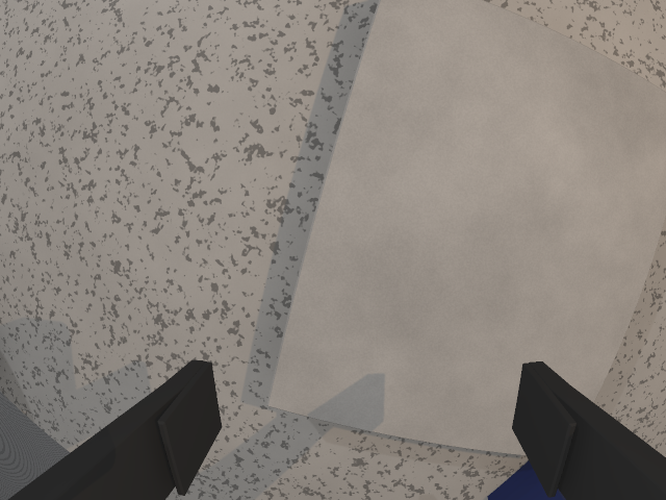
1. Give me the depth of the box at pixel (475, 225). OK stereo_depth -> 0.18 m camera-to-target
0.18 m
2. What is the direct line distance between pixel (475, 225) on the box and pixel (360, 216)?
0.052 m
